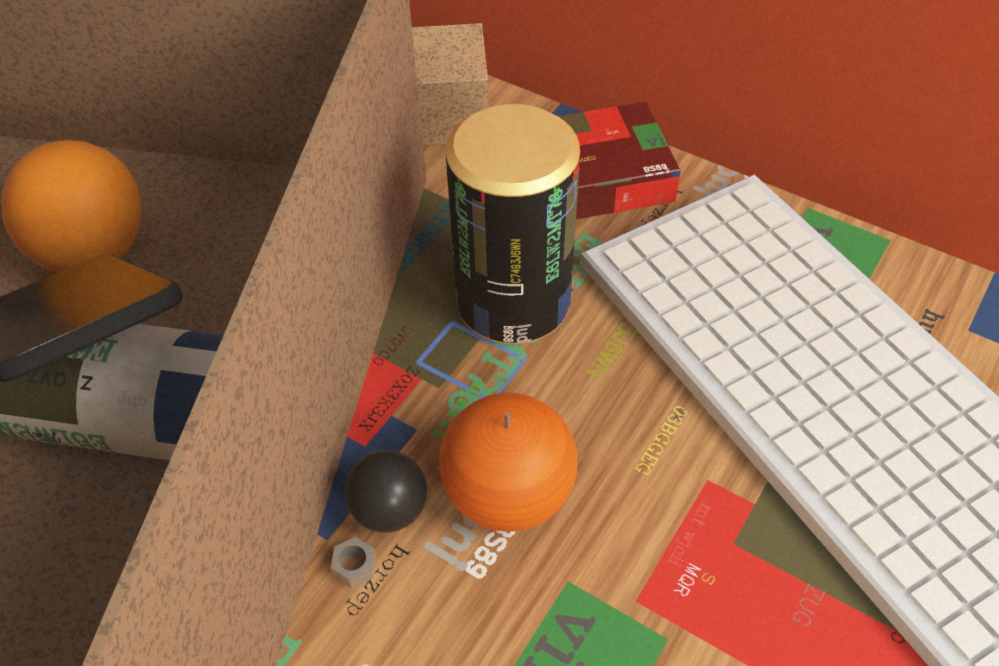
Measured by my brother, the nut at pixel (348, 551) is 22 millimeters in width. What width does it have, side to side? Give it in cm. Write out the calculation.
Real size ~ 2.2 cm (from the question)
There's nothing to calculate: the width is 2.2 cm.
